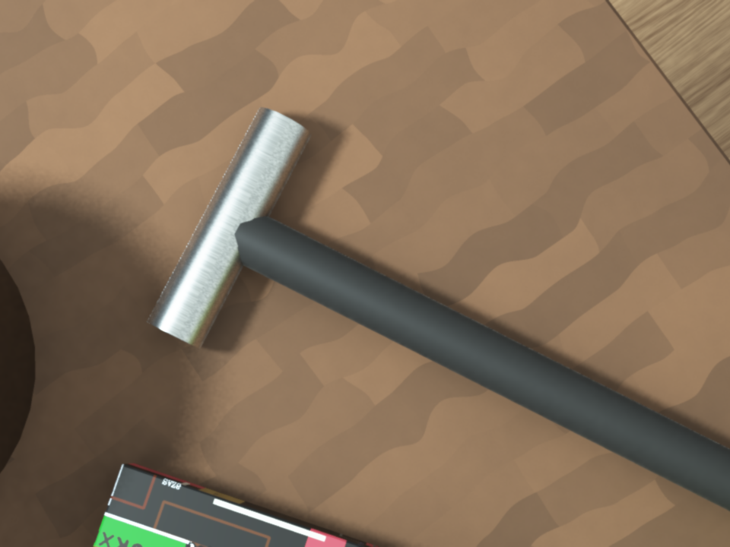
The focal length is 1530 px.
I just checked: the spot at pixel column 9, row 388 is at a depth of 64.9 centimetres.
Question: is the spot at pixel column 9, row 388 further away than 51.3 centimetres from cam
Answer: yep

